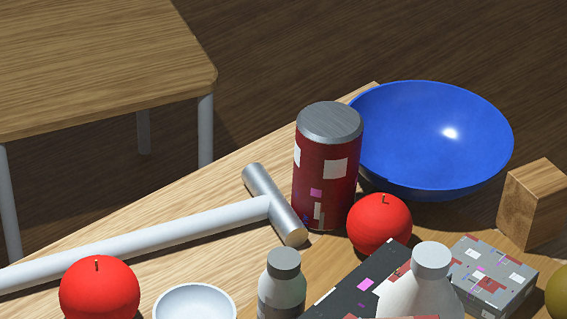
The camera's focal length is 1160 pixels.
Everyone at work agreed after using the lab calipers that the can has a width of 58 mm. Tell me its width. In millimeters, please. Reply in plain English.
58 mm wide.

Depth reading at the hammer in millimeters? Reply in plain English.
Depth: 1038 mm.

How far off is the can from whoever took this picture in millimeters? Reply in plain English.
It's 1008 mm away.

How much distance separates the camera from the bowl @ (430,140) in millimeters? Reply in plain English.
It's 1155 mm away.

